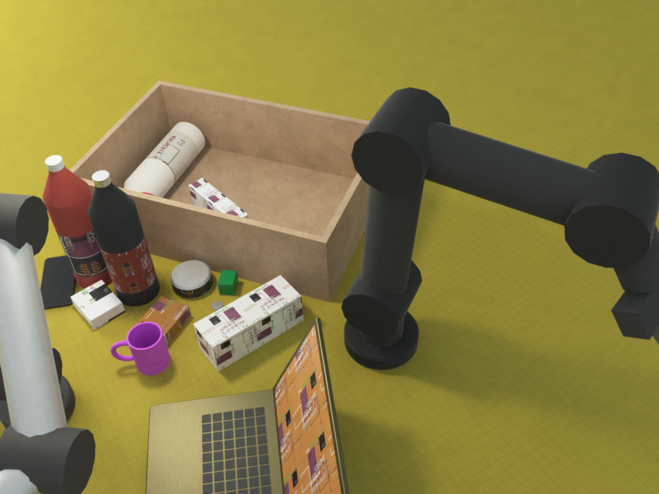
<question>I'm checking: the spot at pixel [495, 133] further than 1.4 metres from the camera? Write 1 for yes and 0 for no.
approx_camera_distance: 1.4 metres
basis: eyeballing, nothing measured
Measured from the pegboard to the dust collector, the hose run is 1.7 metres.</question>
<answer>1.</answer>
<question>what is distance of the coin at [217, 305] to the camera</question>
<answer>The depth is 1.47 metres.</answer>
